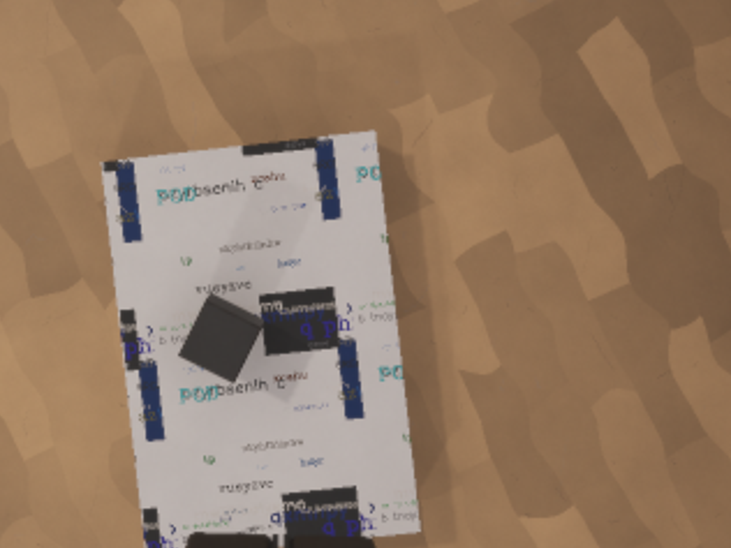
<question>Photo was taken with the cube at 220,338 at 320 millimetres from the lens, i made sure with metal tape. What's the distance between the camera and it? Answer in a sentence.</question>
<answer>It's 320 millimetres.</answer>
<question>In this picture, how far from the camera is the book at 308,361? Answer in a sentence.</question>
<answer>It's 349 millimetres away.</answer>
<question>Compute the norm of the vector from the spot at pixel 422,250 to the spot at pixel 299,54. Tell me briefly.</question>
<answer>103 millimetres</answer>
